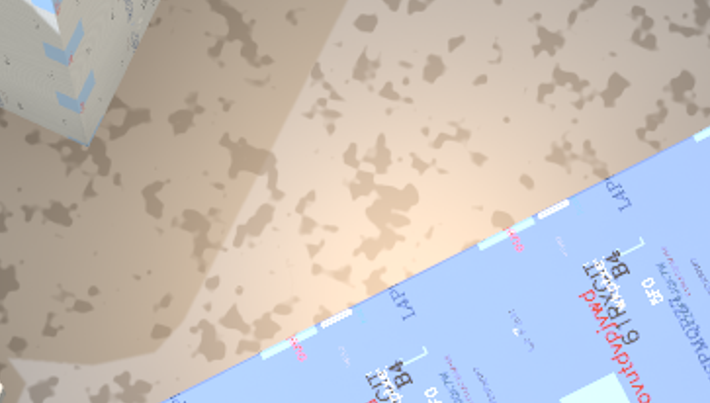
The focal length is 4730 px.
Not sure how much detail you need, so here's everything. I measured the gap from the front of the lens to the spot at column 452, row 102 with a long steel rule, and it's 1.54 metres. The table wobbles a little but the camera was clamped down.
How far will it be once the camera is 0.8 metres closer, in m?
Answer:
0.74
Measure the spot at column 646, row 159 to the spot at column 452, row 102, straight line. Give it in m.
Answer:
0.09
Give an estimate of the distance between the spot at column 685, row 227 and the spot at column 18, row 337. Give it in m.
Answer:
0.22
